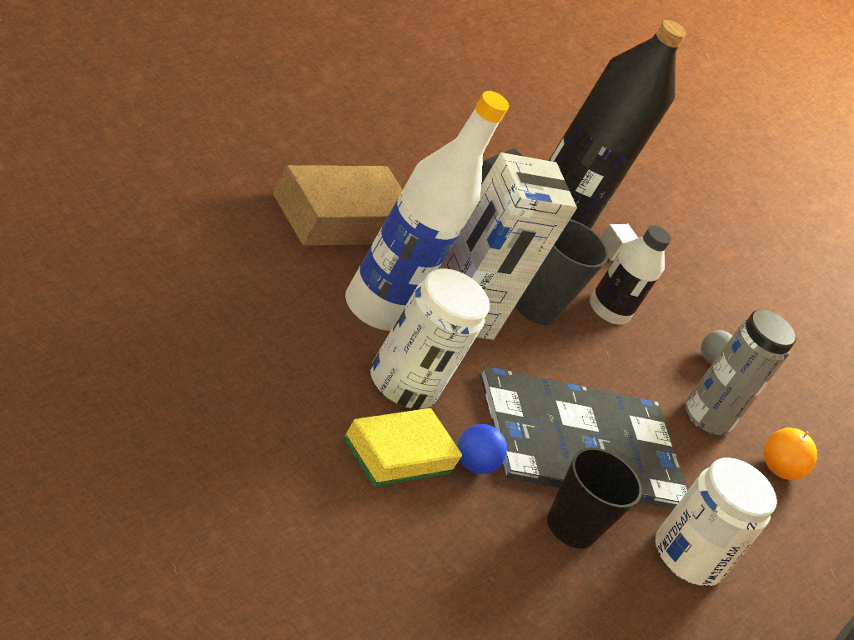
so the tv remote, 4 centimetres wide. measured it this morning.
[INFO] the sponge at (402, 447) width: 7 centimetres
